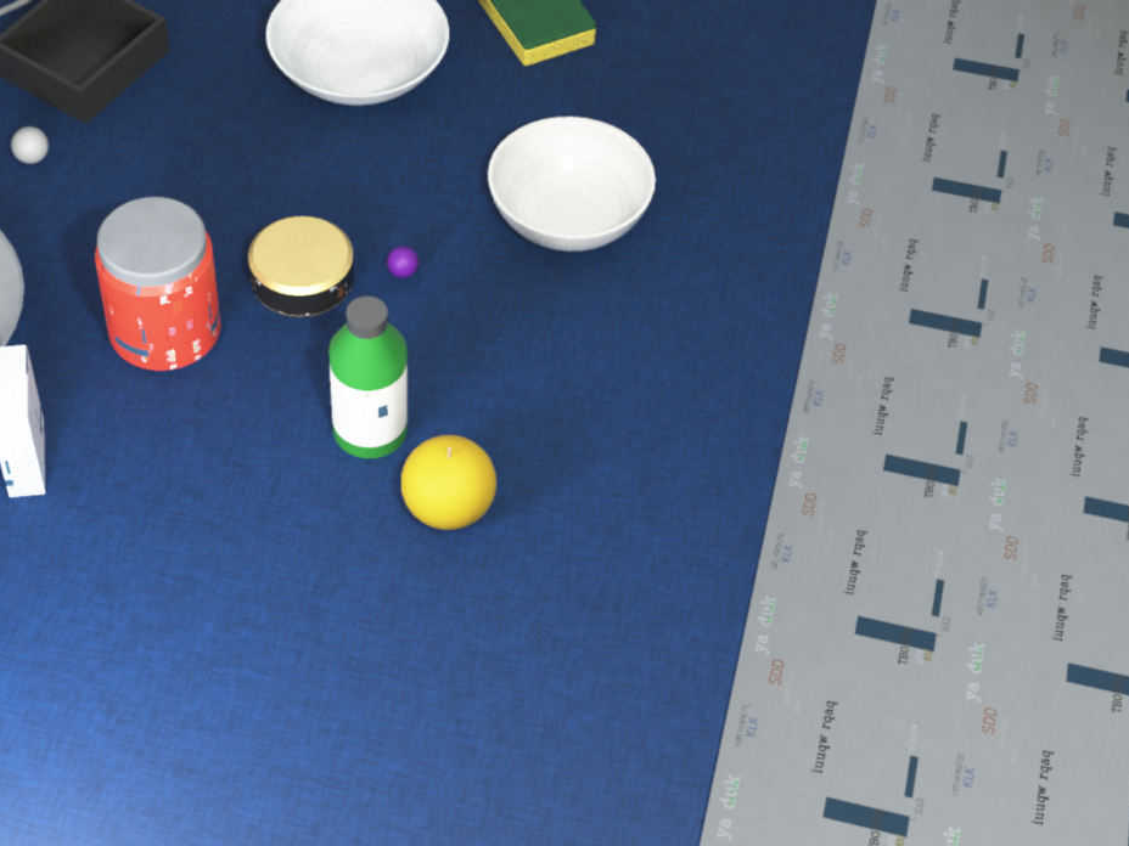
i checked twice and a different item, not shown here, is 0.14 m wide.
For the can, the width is 0.08 m.
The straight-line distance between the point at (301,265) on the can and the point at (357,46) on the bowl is 0.29 m.
